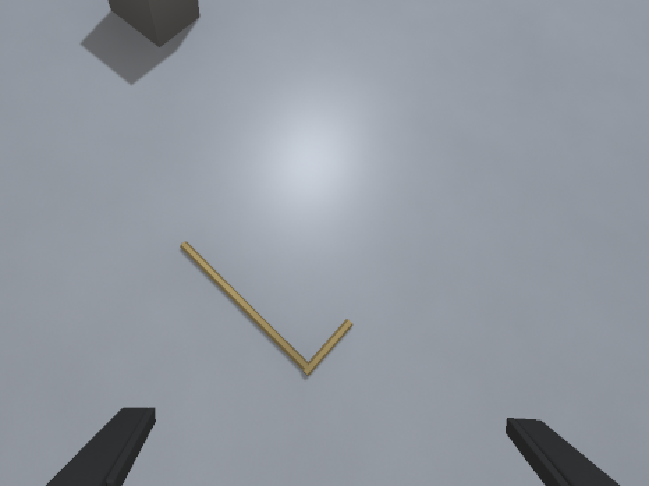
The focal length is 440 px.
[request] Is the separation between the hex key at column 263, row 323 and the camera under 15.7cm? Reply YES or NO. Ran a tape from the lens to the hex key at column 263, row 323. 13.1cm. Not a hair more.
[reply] YES.
